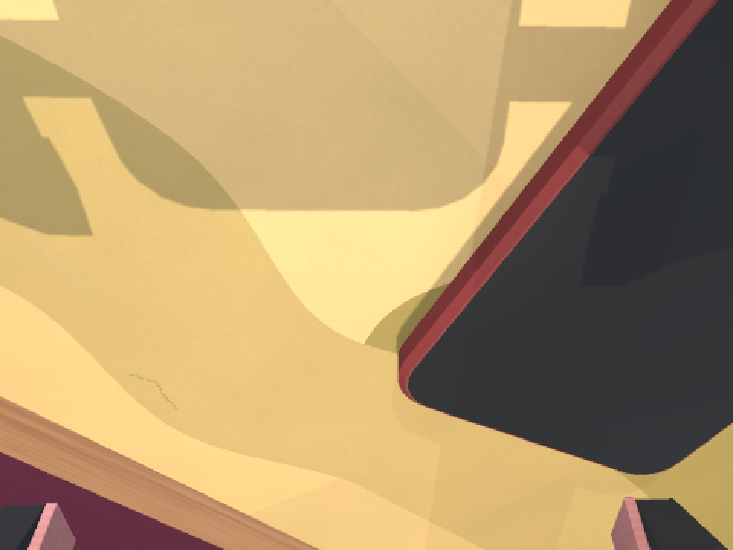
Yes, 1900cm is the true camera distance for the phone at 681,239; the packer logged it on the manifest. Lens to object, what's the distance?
It looks closer to 11.9cm, so I'd double-check that 1900cm.
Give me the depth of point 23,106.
11.6cm.
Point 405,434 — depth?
17cm.
